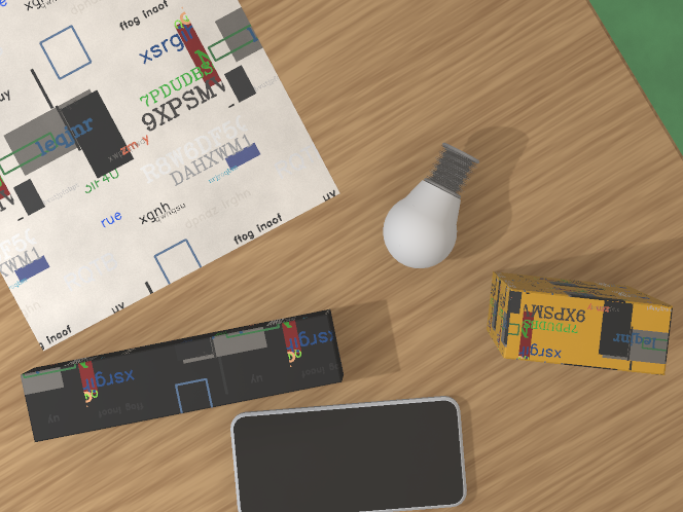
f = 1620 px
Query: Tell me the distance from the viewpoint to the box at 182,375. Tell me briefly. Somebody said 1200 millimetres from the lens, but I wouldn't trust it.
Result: 970 millimetres.
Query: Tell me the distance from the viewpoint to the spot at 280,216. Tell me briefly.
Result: Looks like 1002 millimetres.
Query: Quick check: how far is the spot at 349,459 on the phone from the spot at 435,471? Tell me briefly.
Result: Roughly 54 millimetres in a straight line.
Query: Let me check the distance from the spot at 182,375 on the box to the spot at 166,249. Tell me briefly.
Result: About 85 millimetres, straight-line.
